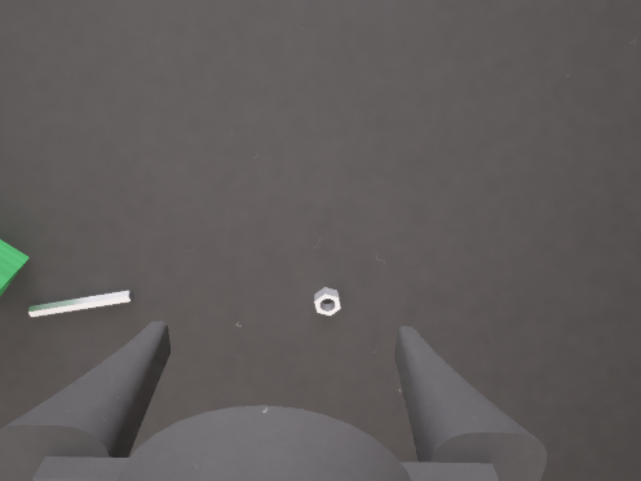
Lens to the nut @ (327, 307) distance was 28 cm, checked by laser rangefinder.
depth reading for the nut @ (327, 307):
28 cm.
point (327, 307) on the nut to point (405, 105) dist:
12 cm.
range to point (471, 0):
21 cm.
